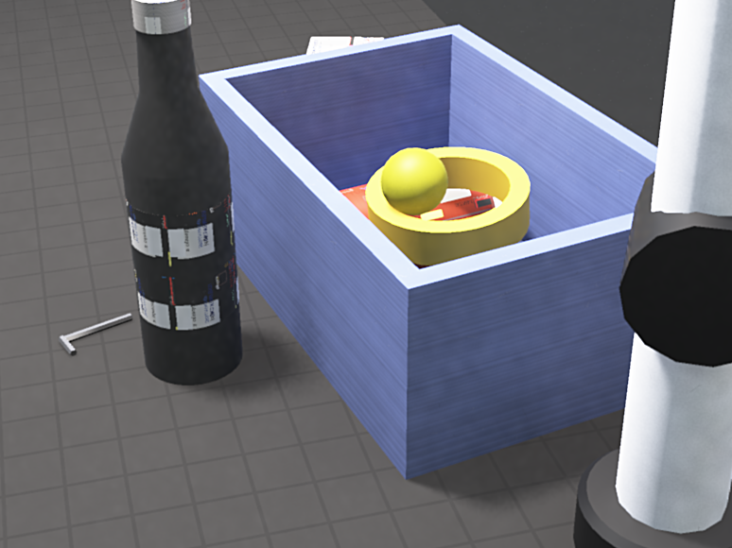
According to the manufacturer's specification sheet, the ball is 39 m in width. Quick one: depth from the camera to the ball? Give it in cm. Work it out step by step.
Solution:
39 m can't be right, so I'll go by the picture.
Physical span ~ 3.9 cm
Edge pixels: (380, 181), (447, 181)
Apparent span = 447 - 380 = 67 px
Focal length ~ 1250 px
Distance from the camera = focal length * physical span / apparent span = 1250 * 3.9 / 67 = 72.8 cm
